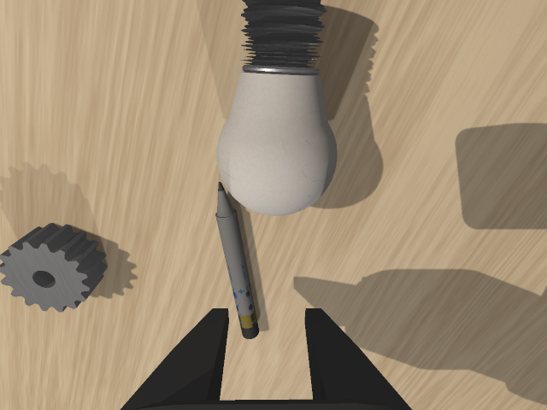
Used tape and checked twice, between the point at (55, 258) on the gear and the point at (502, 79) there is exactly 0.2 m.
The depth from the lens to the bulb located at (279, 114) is 0.087 m.
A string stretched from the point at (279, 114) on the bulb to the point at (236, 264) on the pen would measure 0.08 m.
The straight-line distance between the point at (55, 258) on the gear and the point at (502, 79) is 0.2 m.
